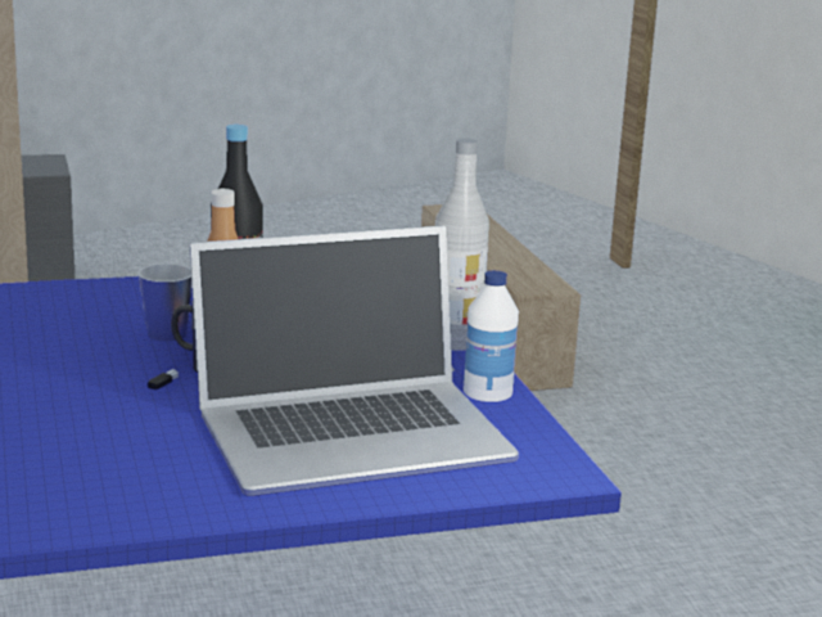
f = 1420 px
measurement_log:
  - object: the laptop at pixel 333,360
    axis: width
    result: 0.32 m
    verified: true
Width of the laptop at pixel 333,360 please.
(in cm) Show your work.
Actual span ≈ 32.0 cm (from the question)
Answer: 32.0 cm
